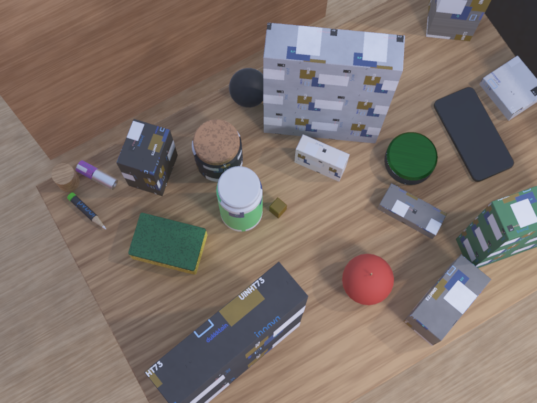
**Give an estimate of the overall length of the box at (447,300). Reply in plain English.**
The longest visible dimension of the box at (447,300) is 0.14 m.

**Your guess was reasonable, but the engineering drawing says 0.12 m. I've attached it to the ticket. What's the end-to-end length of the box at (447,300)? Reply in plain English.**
The longest visible dimension of the box at (447,300) is 0.12 m.

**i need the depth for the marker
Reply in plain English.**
The distance between the lens and the marker is 1.19 m.

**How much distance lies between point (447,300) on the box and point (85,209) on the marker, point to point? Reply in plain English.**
Going straight from point (447,300) on the box to point (85,209) on the marker covers 0.52 m.

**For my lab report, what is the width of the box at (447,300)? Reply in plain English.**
The physical width of the box at (447,300) comes out to 0.05 m.

